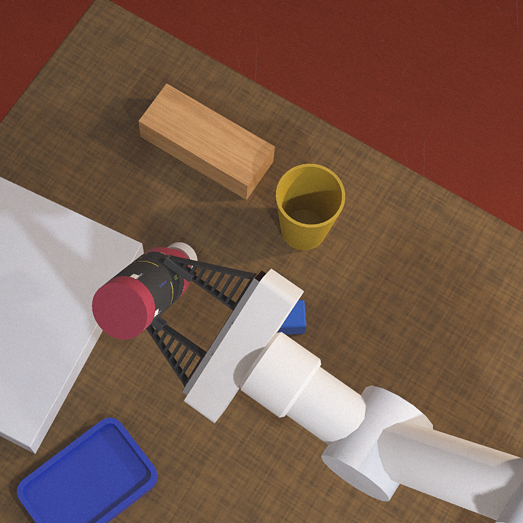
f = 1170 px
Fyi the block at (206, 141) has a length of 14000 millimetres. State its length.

Roughly 137 millimetres. The 14000 millimetres figure must have the wrong number or unit.

